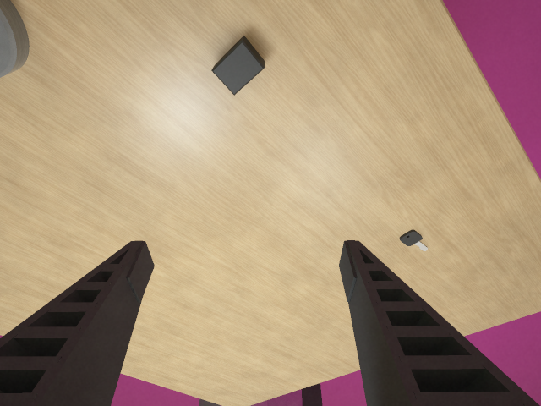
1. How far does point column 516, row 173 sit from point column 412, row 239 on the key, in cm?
approximately 14.3 cm
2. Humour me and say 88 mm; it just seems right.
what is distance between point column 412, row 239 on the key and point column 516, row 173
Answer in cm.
approximately 14.3 cm
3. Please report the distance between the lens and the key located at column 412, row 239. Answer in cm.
approximately 42.3 cm
